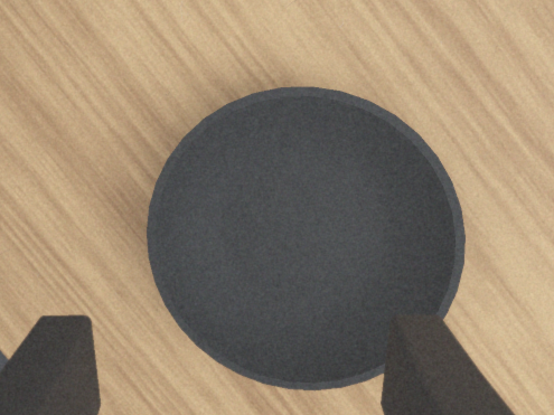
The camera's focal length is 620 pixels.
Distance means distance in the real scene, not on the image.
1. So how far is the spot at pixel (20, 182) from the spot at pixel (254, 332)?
I get 10.6 cm.
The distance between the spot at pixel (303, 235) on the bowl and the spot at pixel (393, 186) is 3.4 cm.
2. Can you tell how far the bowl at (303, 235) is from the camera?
Depth: 21.1 cm.
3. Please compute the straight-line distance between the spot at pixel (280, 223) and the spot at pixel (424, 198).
It comes to 4.8 cm.
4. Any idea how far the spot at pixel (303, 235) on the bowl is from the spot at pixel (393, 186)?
Straight line: 3.4 cm.
